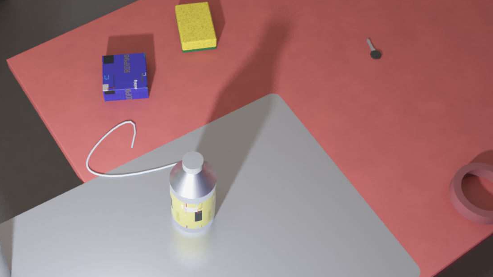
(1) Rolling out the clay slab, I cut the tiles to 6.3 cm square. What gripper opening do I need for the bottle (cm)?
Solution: About 6.6 cm.
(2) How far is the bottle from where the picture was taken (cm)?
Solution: About 94 cm.
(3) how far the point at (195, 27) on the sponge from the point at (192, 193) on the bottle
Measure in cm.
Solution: About 41.4 cm.
